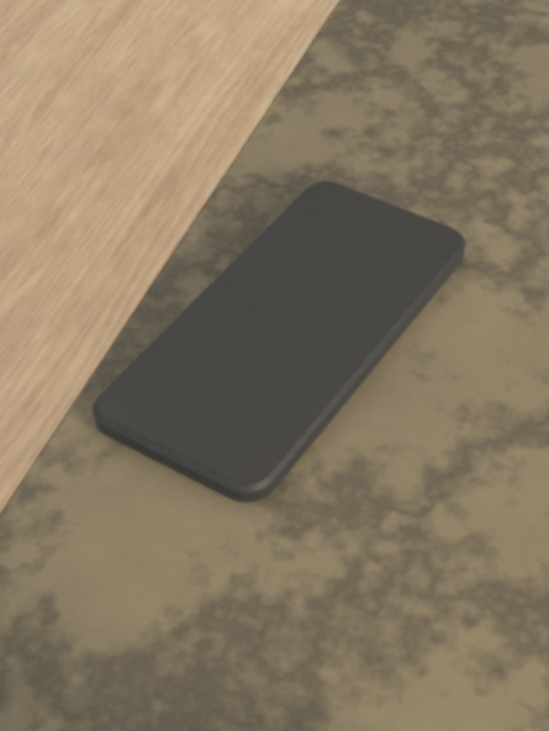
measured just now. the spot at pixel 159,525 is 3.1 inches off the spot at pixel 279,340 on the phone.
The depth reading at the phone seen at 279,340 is 18.4 inches.
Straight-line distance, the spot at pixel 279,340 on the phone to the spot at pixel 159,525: 3.1 inches.
